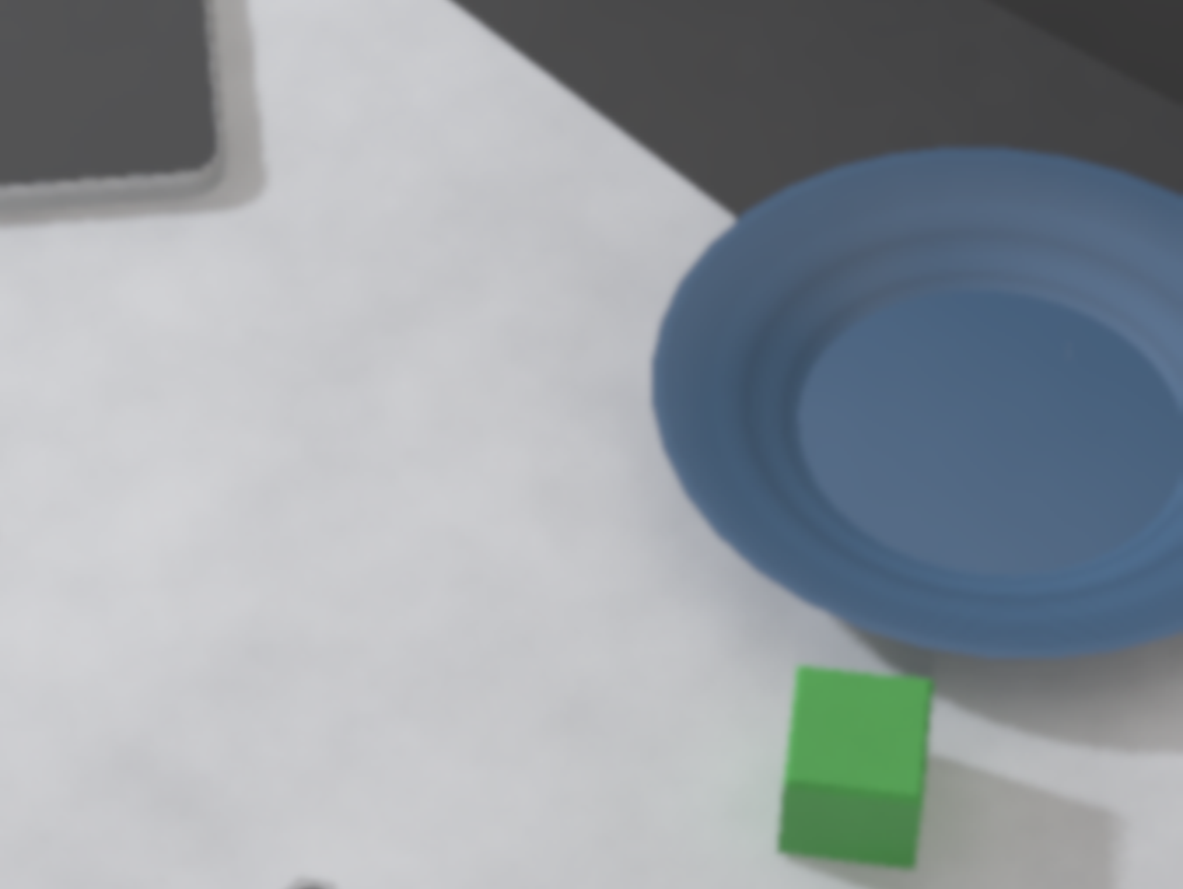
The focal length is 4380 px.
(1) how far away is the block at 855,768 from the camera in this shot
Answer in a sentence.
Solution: The camera is 88.5 centimetres from the block at 855,768.
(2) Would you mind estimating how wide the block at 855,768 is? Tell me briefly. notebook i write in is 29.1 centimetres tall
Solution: 2.8 centimetres, roughly.
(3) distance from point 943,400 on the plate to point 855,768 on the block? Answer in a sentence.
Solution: The distance is about 12.3 centimetres.
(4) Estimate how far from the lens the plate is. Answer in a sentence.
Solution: The plate sits about 97.8 centimetres away.
